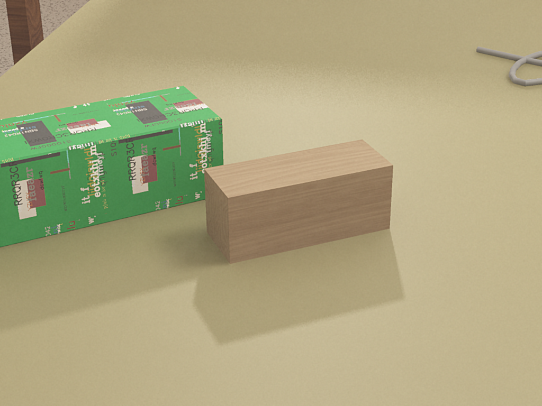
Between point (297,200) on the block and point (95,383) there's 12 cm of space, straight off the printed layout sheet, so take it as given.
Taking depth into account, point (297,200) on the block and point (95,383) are 12 cm apart.
